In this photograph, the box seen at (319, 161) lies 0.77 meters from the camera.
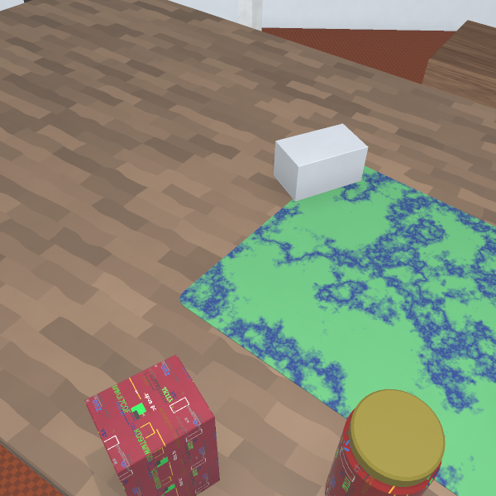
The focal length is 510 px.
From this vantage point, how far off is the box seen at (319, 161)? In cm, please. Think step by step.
Distance = 77.0 cm, as given
There's nothing to calculate: the depth is 77.0 cm.
